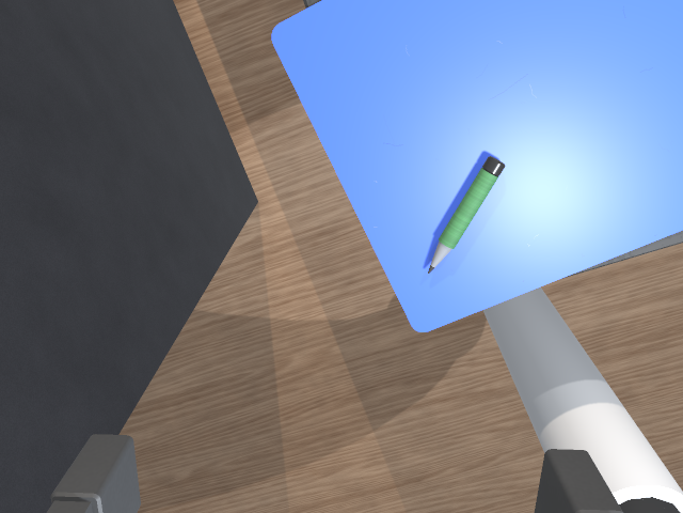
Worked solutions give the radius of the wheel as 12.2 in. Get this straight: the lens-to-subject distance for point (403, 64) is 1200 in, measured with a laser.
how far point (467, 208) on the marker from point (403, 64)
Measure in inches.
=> 3.9 in
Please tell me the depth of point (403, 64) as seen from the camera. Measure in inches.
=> It looks closer to 14 in, so I'd double-check that 1200 in.
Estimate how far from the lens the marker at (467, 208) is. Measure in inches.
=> 14.8 in
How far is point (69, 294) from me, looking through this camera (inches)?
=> 17.5 in
